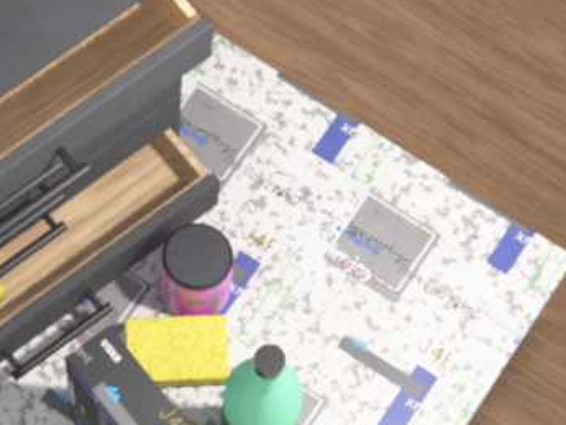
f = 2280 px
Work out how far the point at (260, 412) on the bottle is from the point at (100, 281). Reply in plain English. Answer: The distance is about 0.3 m.
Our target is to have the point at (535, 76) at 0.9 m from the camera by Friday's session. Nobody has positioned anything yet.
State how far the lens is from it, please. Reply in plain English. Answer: About 3.58 m from the camera.
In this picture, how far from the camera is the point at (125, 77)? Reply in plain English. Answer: Approximately 2.06 m.
